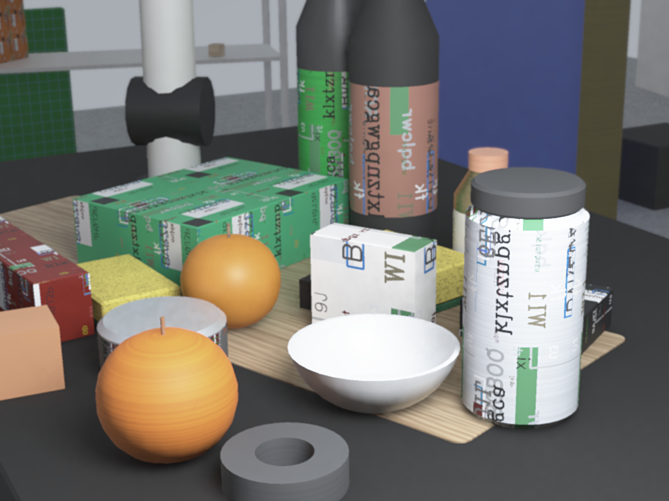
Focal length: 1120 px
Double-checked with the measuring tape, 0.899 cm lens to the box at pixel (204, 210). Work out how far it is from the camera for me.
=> I think there's been a mix-up: it looks like 0.899 m, not 0.899 cm.
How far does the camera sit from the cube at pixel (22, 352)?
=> Close to 0.705 m.
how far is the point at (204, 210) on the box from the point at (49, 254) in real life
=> Roughly 0.131 m.
